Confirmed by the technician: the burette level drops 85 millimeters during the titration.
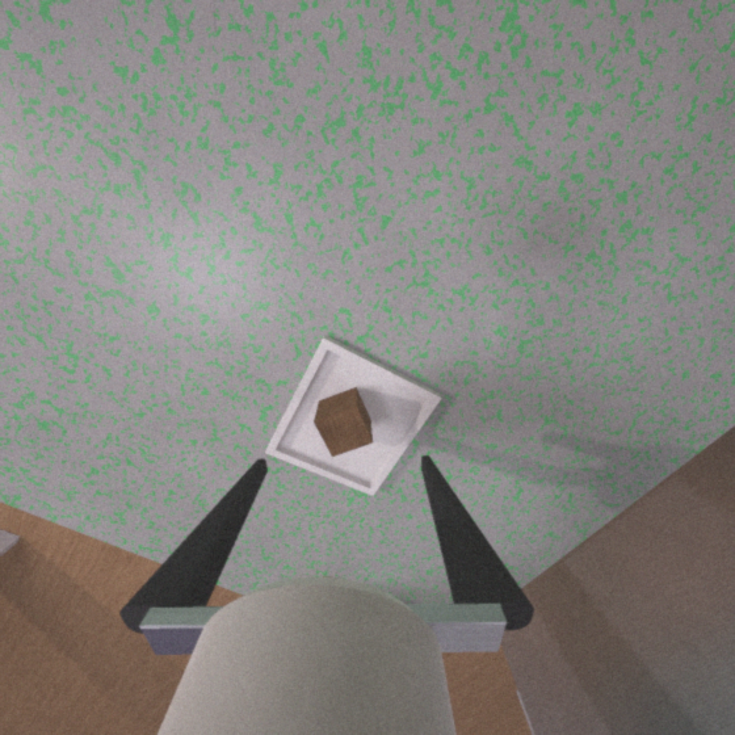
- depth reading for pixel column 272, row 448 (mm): 243
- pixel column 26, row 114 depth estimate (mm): 167
